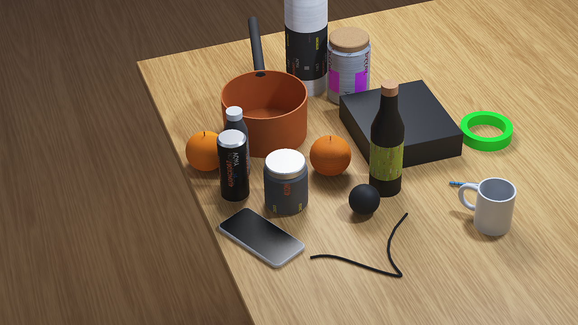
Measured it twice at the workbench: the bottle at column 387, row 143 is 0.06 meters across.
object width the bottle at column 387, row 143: 0.06 meters
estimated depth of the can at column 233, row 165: 1.77 meters
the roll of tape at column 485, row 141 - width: 0.1 meters
